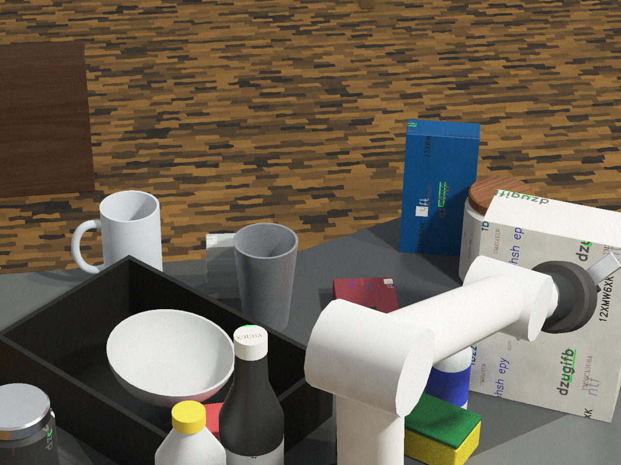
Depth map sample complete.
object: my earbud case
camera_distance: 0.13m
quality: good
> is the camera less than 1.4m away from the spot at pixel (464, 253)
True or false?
false
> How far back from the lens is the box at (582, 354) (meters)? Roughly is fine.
1.5m
